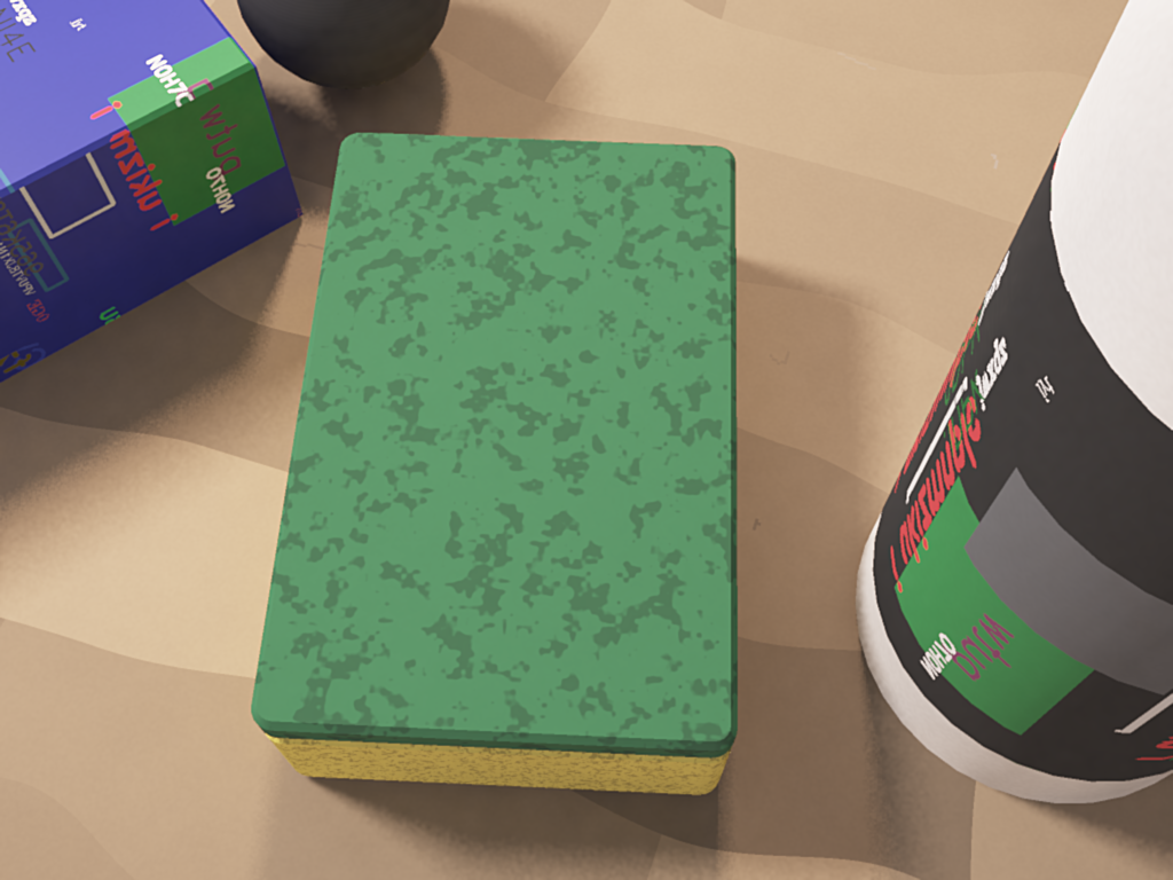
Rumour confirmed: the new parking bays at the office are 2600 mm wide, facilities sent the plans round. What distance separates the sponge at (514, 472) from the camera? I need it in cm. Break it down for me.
True size: about 6.4 cm
Endpoints: (293, 450), (735, 471)
Apparent size = sqrt((735 - 293)^2 + (471 - 450)^2) = 442 px
Focal length: about 1360 px
Distance = focal length * true size / apparent size = 1360 * 6.4 / 442 = 19.7 cm
